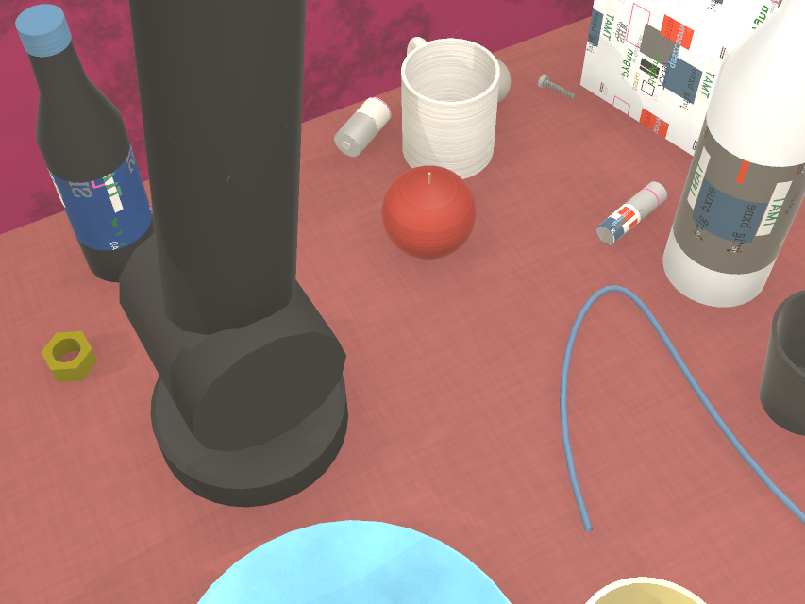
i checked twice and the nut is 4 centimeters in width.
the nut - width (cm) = 4
